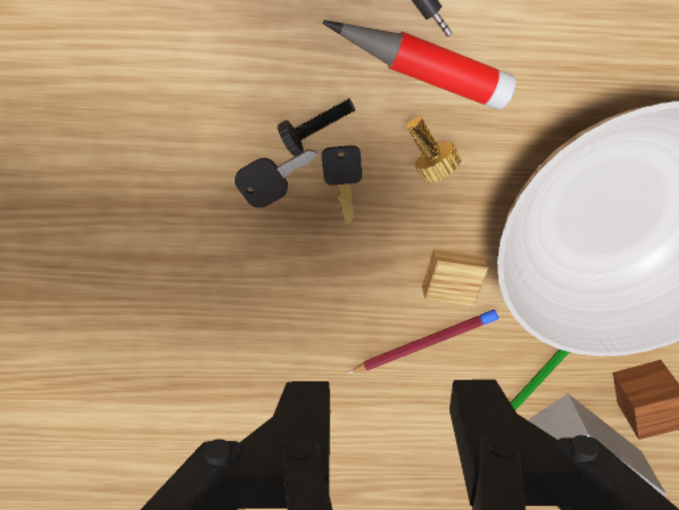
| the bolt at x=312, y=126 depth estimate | 30.4cm. |
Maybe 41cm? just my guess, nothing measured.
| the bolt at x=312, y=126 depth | 30.4cm. |
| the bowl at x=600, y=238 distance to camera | 35.5cm. |
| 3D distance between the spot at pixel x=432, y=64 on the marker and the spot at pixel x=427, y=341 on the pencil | 19.1cm. |
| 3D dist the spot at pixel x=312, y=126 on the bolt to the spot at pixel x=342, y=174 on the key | 3.7cm. |
